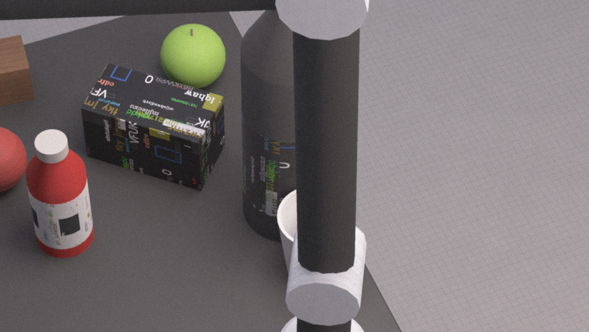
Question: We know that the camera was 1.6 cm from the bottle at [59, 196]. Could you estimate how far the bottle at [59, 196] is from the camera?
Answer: 1.6 cm can't be right. It looks like about 1.59 meters.

